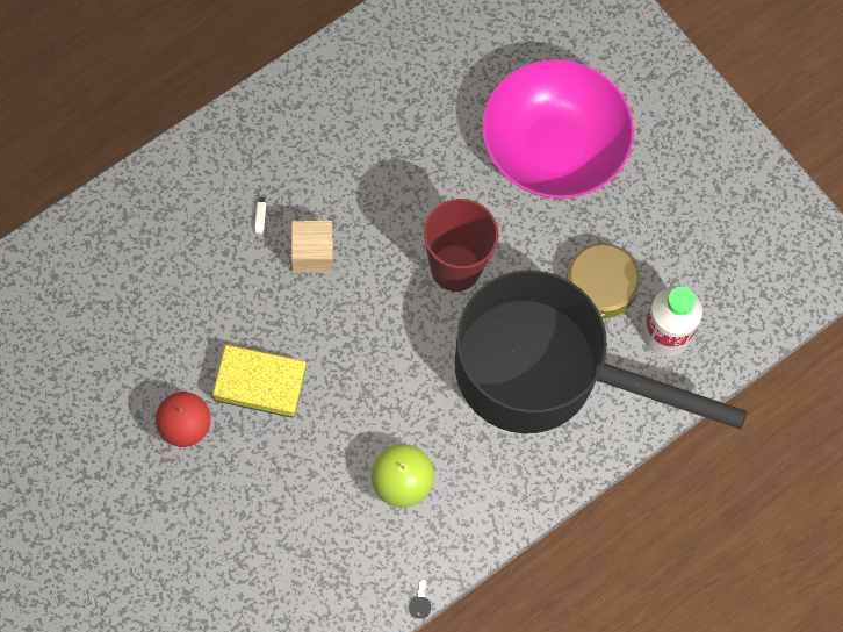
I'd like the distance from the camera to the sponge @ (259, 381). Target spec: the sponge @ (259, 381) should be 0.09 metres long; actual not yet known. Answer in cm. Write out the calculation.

Real size ≈ 9.7 cm
Edge pixels: (218, 372), (299, 389)
Size in pixels = √((299 − 218)² + (389 − 372)²) = 83 px
Focal length ≈ 2140 px
Depth = focal length × real size / size in pixels = 2140 × 9.7 / 83 = 250.1 cm
